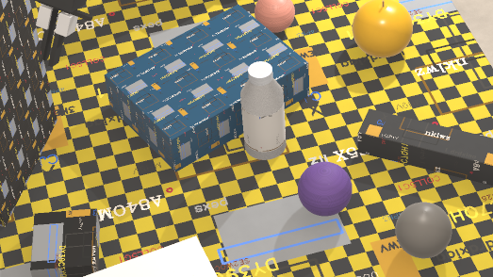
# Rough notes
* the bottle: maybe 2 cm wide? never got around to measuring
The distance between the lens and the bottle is 163 cm.
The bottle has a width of 5 cm.
